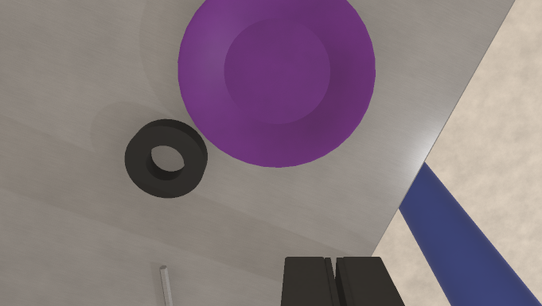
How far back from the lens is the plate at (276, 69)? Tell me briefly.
The plate at (276, 69) sits 35.5 centimeters from the camera.

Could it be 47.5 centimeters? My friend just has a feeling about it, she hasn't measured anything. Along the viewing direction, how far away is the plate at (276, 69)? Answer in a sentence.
The plate at (276, 69) has a depth from the camera of 35.5 centimeters.

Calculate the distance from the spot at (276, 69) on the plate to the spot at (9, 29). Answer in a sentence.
The vector from the spot at (276, 69) on the plate to the spot at (9, 29) has a length of 20.9 centimeters.

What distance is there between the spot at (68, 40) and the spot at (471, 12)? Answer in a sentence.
In the real scene, the spot at (68, 40) and the spot at (471, 12) are separated by 32.1 centimeters, point to point.

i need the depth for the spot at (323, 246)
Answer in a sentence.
The camera sees the spot at (323, 246) at a depth of 42.4 centimeters.

